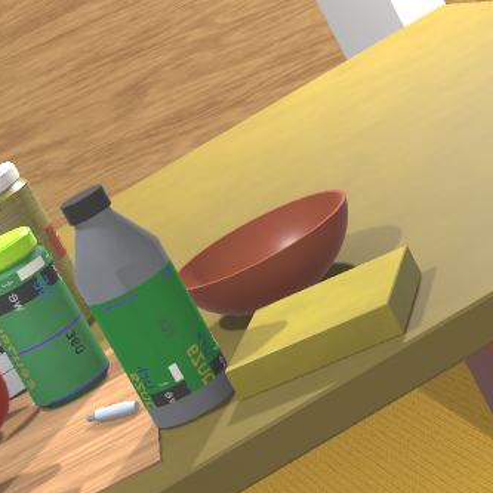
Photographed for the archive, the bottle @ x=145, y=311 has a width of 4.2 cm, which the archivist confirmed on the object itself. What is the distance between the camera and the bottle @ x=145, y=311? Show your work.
Actual size ≈ 4.2 cm (your figure)
Edges: (100, 325), (181, 280)
Size in the image = √((181 − 100)² + (325 − 280)²) = 93 px
Focal length ≈ 1840 px
Distance from the camera = focal length × actual size ÷ size in the image = 1840 × 4.2 ÷ 93 = 83.1 cm
